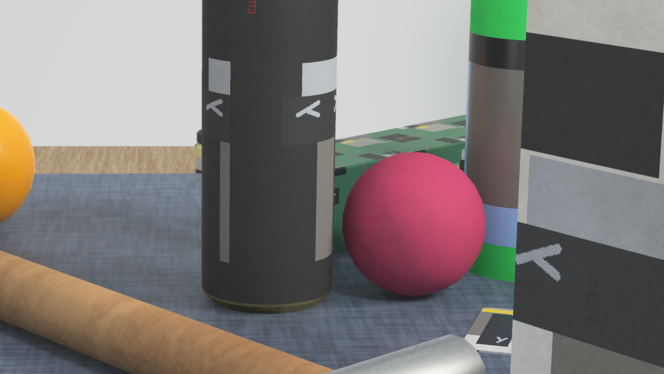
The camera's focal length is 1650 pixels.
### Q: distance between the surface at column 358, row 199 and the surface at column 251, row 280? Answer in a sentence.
Between the surface at column 358, row 199 and the surface at column 251, row 280, the distance is 5.5 centimeters.

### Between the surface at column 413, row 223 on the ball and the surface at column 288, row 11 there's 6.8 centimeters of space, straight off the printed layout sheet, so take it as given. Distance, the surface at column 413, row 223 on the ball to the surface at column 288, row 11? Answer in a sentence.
The segment joining the surface at column 413, row 223 on the ball and the surface at column 288, row 11 has a length of 6.8 centimeters.

